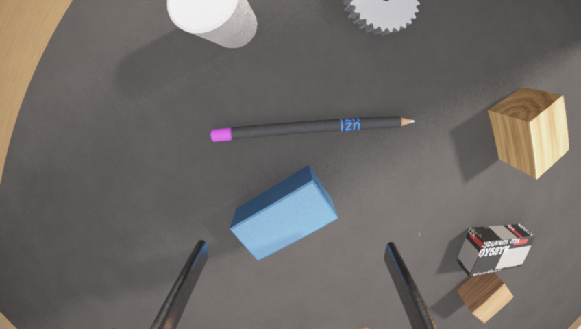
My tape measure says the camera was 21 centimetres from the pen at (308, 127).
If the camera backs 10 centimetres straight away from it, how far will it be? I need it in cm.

31 centimetres

